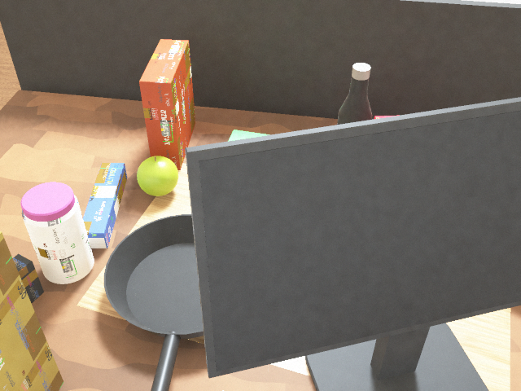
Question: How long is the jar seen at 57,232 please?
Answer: 0.16 metres.

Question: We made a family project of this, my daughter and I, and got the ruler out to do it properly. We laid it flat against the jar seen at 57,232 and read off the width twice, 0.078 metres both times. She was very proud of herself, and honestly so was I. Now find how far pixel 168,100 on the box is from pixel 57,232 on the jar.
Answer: 0.32 metres.

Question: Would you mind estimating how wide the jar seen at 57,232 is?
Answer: 0.078 metres.

